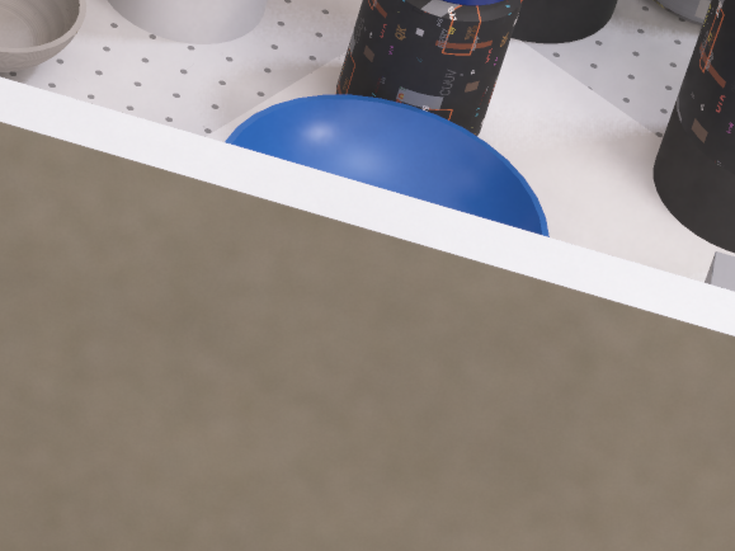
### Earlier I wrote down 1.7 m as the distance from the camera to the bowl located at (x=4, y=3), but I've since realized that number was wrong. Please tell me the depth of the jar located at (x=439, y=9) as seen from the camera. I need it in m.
2.52 m

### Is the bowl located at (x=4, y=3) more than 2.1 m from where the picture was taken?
yes

